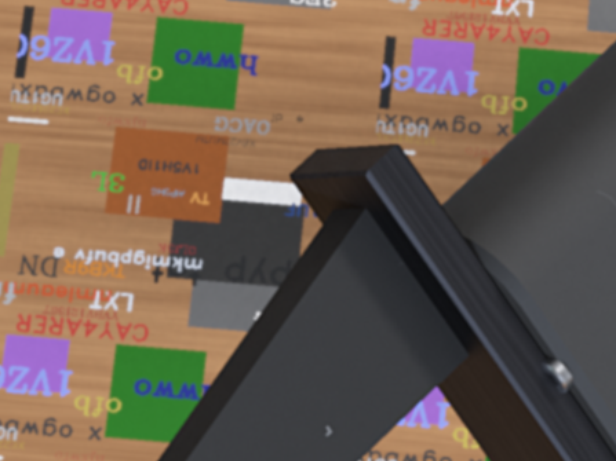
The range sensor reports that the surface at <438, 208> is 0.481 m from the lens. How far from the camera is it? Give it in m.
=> 0.481
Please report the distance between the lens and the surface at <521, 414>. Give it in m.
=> 0.49
